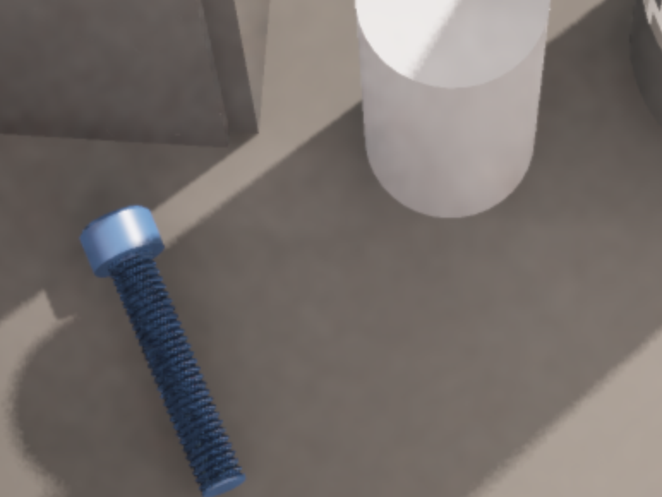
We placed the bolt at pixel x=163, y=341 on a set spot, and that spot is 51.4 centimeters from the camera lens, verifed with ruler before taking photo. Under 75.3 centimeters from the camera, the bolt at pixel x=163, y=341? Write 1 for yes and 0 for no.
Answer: 1
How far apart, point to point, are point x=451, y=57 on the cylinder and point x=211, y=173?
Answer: 8.4 centimeters
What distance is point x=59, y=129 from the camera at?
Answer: 52.9 centimeters
